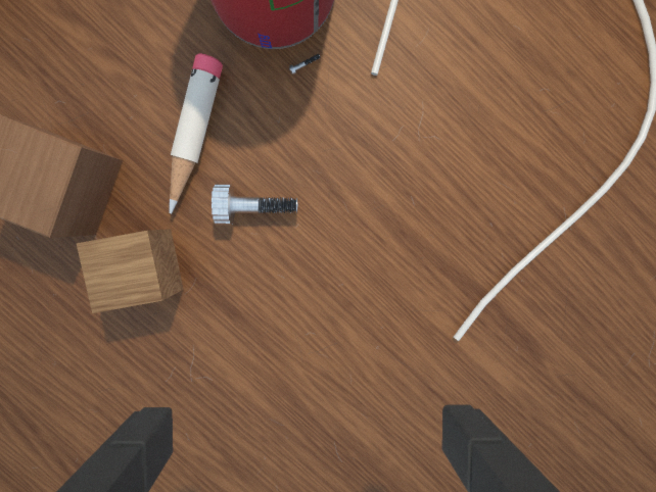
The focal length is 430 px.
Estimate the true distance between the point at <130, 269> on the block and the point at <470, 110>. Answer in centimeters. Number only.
21.8

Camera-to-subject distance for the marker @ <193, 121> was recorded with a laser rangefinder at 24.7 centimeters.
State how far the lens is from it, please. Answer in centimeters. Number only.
24.7

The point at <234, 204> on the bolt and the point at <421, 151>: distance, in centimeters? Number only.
11.8

